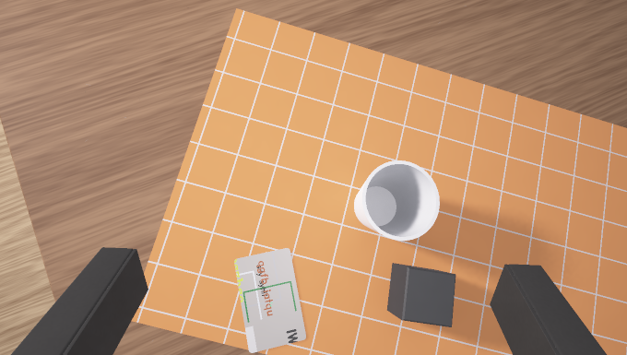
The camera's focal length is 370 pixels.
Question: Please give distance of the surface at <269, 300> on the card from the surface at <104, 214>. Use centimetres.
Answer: 17.5cm

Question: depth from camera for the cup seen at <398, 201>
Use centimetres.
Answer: 37cm

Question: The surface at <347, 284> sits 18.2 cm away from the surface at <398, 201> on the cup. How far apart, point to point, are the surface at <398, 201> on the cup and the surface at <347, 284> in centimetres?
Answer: 18.2cm

